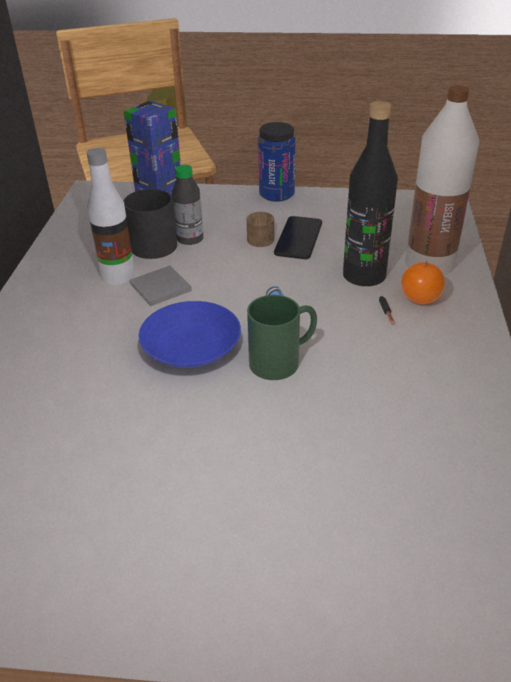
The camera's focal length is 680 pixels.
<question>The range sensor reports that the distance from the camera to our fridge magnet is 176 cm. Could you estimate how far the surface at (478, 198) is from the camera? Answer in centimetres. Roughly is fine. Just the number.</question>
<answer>308</answer>
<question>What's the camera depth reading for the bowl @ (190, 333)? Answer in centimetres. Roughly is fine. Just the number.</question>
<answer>106</answer>
